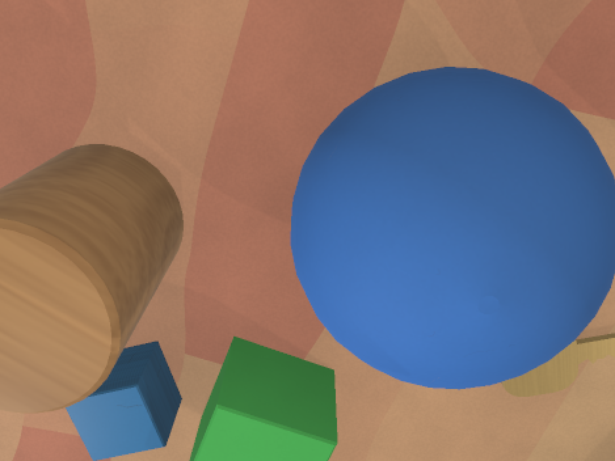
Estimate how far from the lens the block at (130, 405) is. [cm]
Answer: 15.5 centimetres
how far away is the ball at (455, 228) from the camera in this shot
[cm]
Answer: 9 centimetres
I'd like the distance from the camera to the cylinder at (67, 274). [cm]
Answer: 10.2 centimetres
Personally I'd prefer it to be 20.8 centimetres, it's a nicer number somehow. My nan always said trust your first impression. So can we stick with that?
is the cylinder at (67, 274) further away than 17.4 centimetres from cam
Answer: no
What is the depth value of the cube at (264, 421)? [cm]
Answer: 14.4 centimetres
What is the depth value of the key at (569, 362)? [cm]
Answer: 17 centimetres
